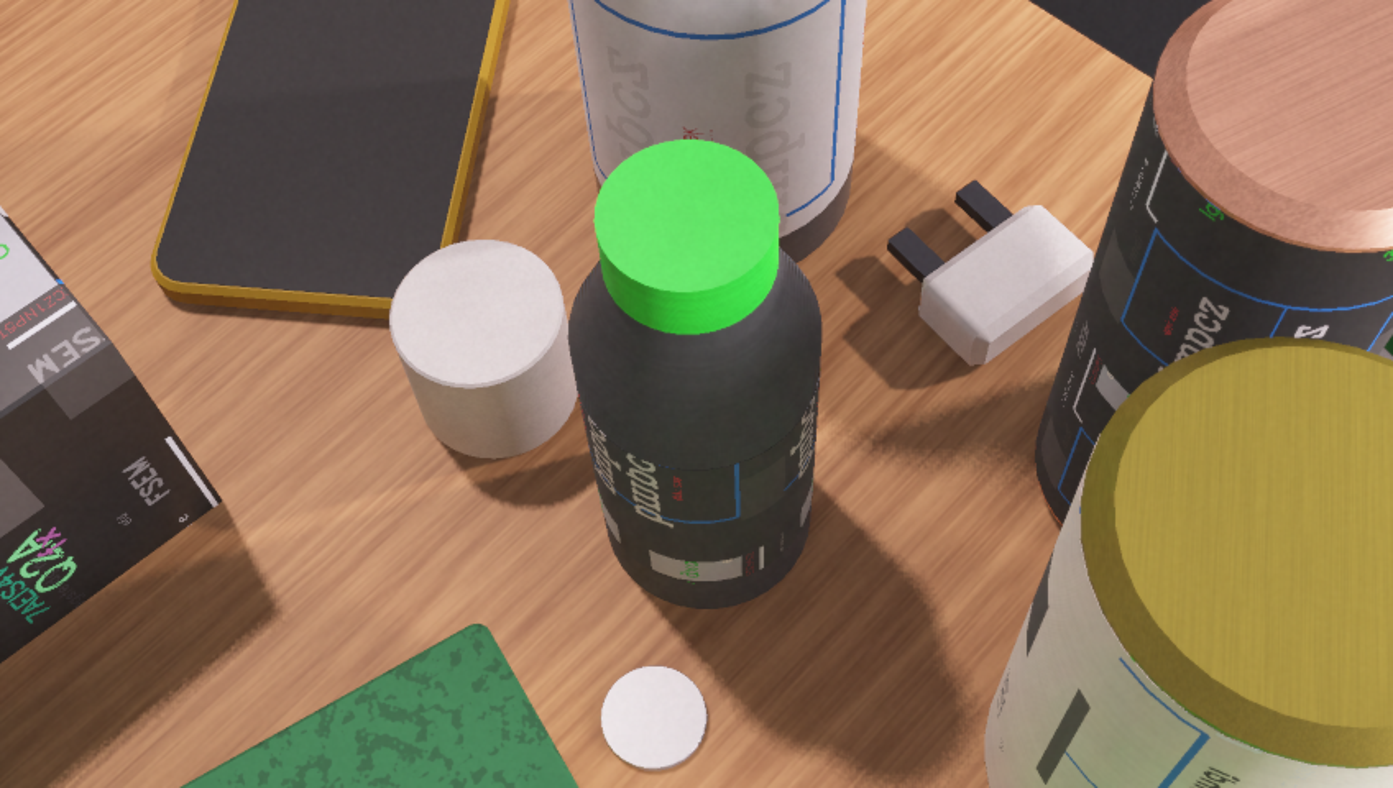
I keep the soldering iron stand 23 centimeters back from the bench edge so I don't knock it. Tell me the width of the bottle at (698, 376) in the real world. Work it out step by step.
Distance from the camera: about 28.5 cm
Edge pixels: (575, 374), (818, 374)
Size in pixels = 818 - 575 = 243 px
Focal length: about 1610 px
Physical size = distance from the camera * size in pixels / focal length = 28.5 * 243 / 1610 = 4.3 cm
